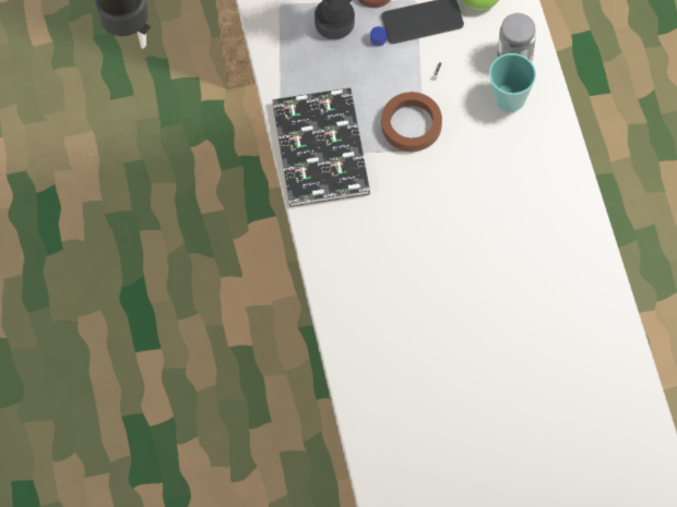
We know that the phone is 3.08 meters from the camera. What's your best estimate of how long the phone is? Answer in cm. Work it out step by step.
Depth: about 308.0 cm (your figure)
Edges: (386, 28), (459, 11)
Size in the image = sqrt((459 - 386)^2 + (28 - 11)^2) = 75 px
Focal length: about 2180 px
Actual size = depth * size in the image / focal length = 308.0 * 75 / 2180 = 10.6 cm
